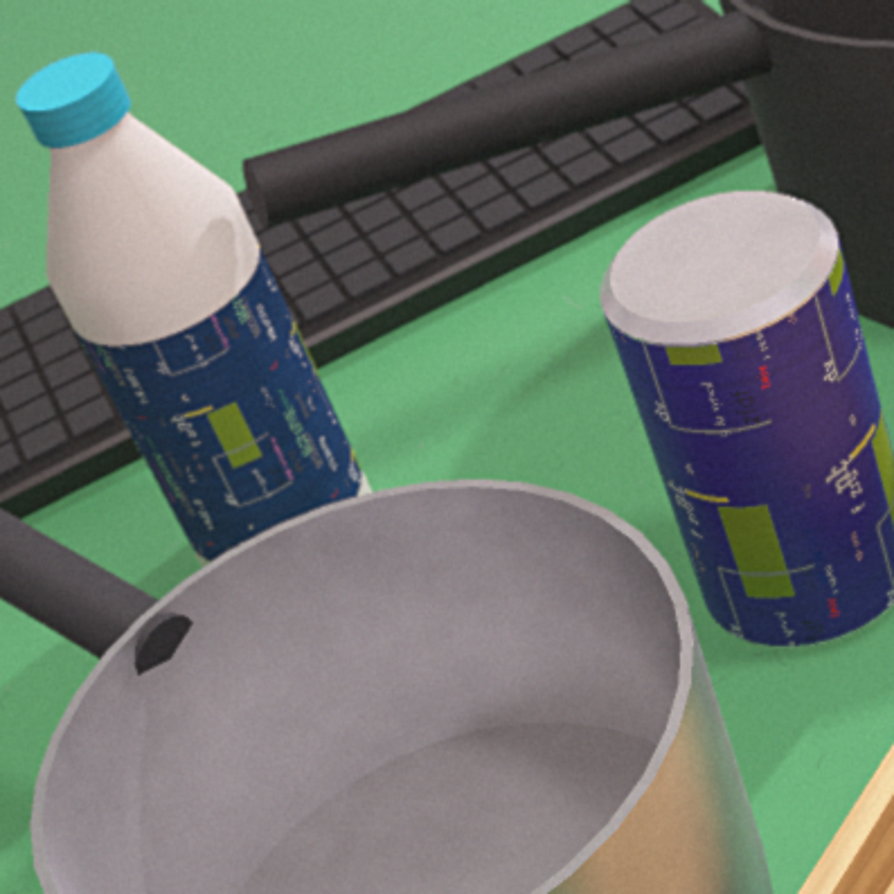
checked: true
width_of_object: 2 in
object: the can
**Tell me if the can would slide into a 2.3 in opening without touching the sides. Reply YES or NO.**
YES

